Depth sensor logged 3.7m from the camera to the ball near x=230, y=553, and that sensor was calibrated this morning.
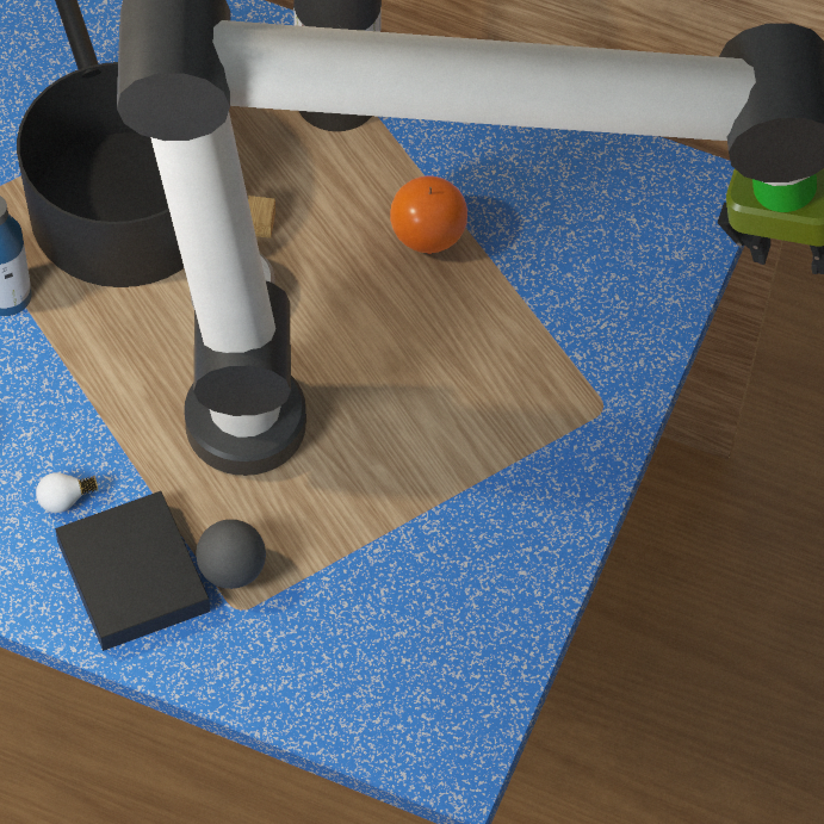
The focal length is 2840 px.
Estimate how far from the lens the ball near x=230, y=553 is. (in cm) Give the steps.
Distance from the camera ≈ 370.0 cm (as stated)
There's nothing to calculate: the depth is 370.0 cm.
